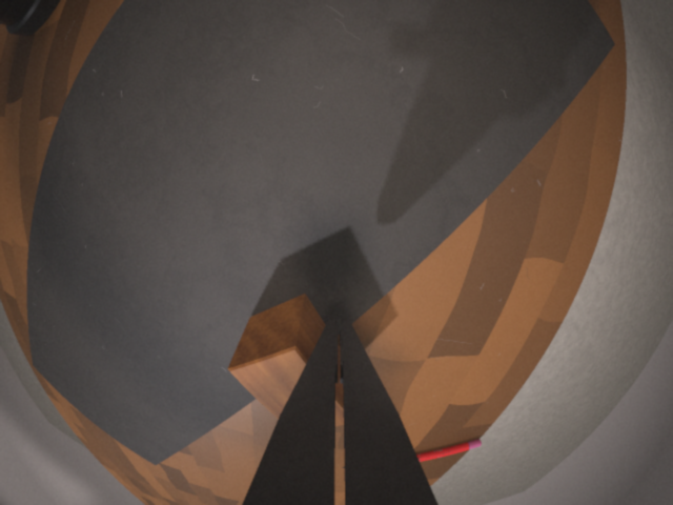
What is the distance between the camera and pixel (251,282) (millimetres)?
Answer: The range from the camera to pixel (251,282) is 146 mm.
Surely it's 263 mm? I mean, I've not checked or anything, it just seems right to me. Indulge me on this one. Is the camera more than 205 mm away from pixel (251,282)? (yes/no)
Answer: No.
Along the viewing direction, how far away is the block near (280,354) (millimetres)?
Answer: The depth of the block near (280,354) is 108 mm.
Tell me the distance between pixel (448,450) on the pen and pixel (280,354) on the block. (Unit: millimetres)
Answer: Straight-line distance, pixel (448,450) on the pen to pixel (280,354) on the block: 241 mm.
